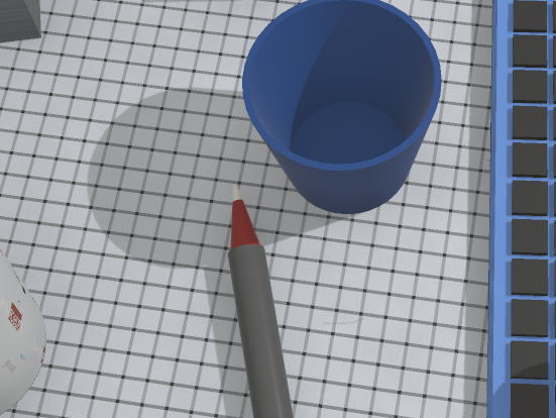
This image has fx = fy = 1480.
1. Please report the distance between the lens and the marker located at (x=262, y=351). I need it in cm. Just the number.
64.6
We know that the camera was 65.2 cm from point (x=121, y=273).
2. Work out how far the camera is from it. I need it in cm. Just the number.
65.2
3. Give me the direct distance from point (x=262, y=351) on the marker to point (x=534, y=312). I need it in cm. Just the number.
11.4
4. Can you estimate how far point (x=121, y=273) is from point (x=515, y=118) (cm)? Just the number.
18.6
